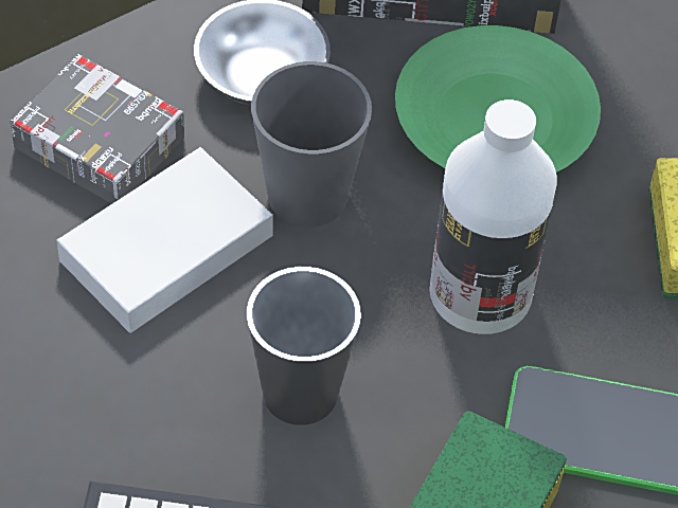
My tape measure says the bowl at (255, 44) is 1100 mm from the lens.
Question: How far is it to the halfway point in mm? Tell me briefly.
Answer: That comes to 550 mm.

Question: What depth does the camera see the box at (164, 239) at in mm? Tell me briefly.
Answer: The box at (164, 239) is at a depth of 997 mm.

